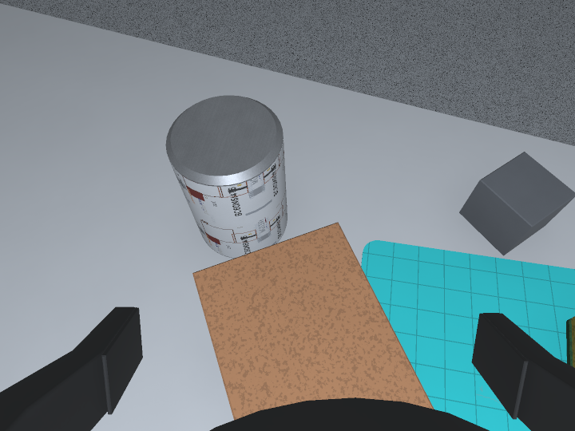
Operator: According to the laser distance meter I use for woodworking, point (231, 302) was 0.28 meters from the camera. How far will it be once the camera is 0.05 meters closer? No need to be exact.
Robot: 0.23 meters.
